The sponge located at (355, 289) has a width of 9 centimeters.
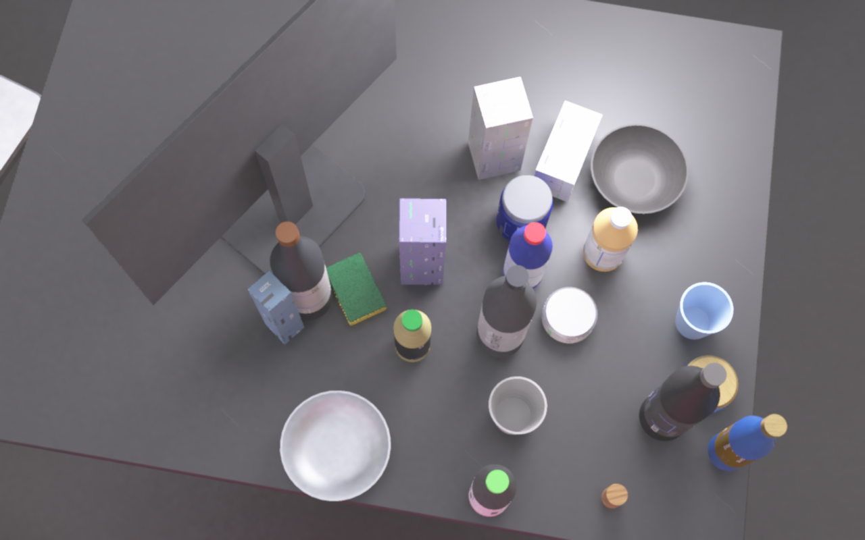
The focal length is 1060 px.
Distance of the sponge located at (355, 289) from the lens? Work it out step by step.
Physical size = 9.0 cm (as stated)
Endpoints: (336, 297), (373, 280)
Size in the image = √((373 − 336)² + (297 − 280)²) = 41 px
Depth = focal length × physical size ÷ size in the image = 1060 × 9.0 ÷ 41 = 232.7 cm
